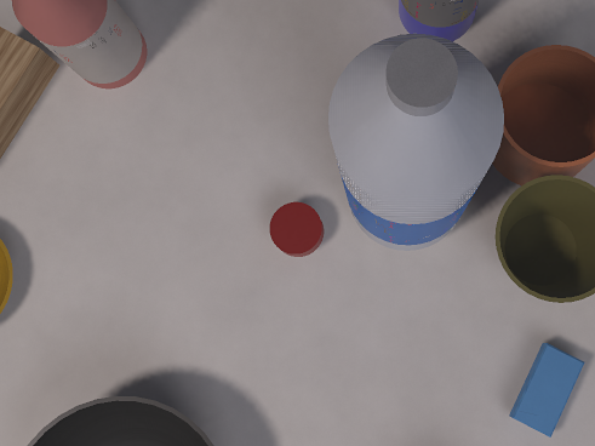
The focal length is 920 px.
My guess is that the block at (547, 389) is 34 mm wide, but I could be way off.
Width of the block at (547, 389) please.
The block at (547, 389) has a width of 31 mm.

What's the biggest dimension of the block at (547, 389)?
The span of the block at (547, 389) along its longest direction is 57 mm.

